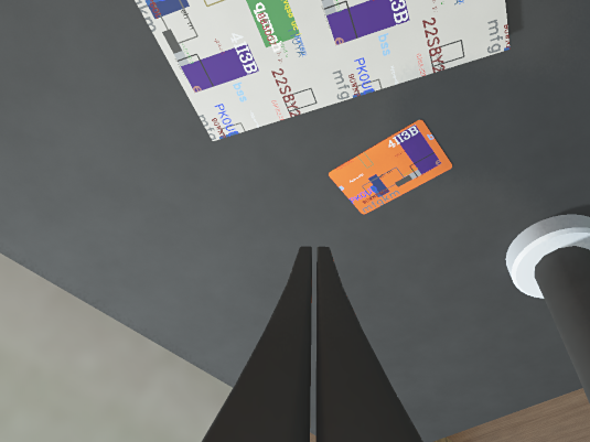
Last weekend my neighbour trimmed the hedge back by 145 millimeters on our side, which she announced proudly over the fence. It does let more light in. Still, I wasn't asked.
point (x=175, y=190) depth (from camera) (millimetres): 416
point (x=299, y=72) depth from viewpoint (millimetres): 332
